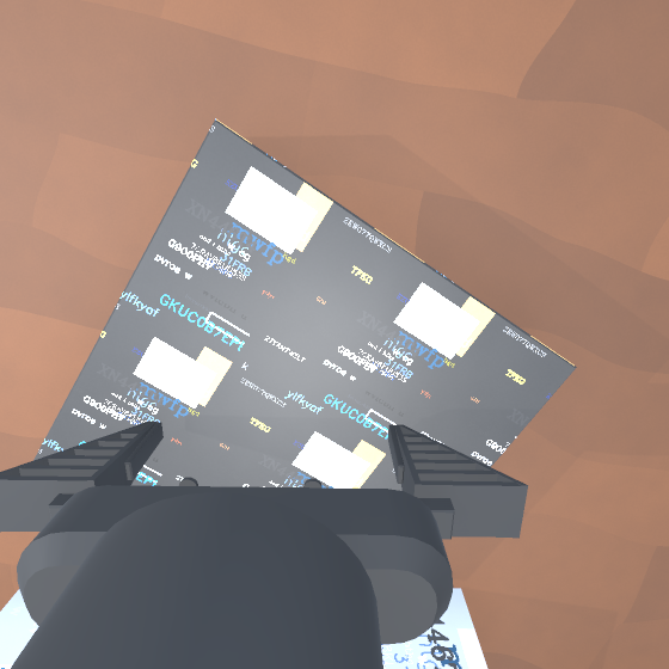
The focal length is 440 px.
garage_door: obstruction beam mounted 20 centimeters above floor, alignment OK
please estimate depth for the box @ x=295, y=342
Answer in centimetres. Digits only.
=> 17
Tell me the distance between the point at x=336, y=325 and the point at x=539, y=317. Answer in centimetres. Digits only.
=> 10.6
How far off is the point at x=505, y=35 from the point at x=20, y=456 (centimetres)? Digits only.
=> 30.2
